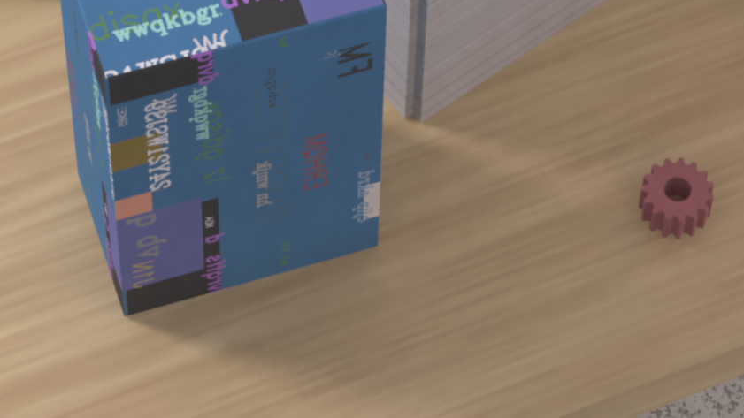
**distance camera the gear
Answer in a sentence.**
I'd say 1.37 m.

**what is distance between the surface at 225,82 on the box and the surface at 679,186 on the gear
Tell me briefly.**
Around 0.21 m, point to point.

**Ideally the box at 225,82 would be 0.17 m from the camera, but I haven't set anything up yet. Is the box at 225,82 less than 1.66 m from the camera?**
Yes.

